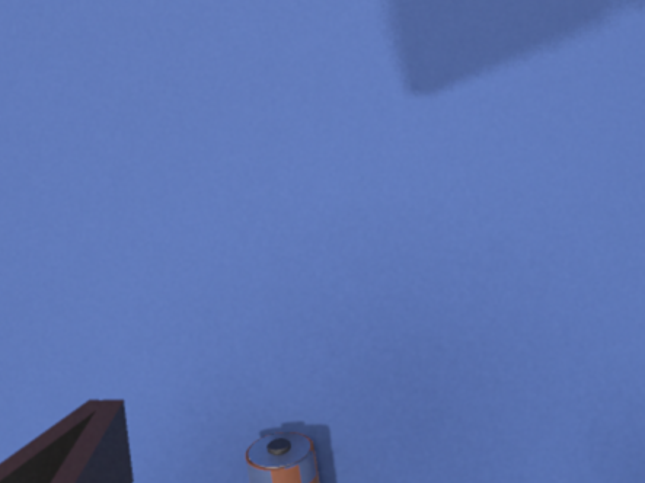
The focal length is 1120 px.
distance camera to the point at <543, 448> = 0.235 meters
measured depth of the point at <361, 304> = 0.225 meters
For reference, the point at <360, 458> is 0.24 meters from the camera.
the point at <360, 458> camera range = 0.24 meters
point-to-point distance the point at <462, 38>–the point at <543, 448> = 0.09 meters
